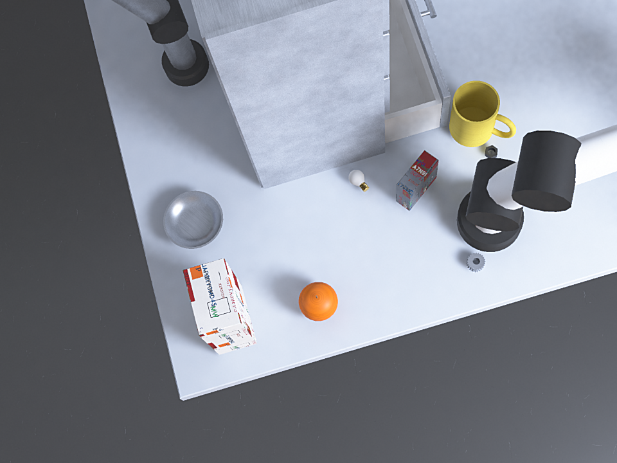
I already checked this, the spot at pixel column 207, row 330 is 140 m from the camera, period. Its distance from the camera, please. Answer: It looks closer to 136 cm, so I'd double-check that 140 m.
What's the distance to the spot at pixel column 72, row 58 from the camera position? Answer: About 260 cm.
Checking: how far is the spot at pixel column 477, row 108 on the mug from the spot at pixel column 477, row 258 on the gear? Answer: About 26 cm.
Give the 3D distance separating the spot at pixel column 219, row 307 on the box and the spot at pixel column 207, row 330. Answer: About 4 cm.
